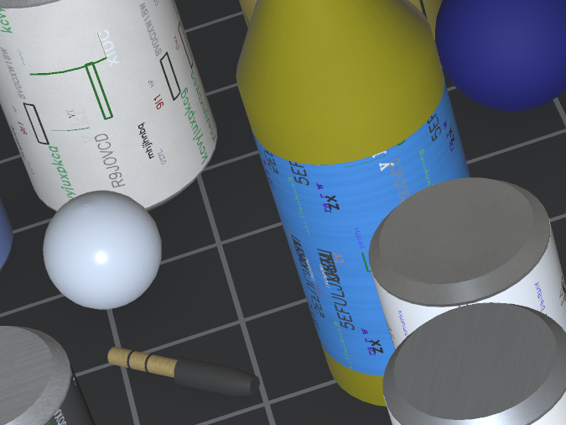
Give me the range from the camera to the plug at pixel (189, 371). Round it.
Estimated at 100 cm.
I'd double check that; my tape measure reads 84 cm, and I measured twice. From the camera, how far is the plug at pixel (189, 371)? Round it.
From what you told me, 84 cm.
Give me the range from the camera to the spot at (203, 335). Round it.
The depth is 86 cm.
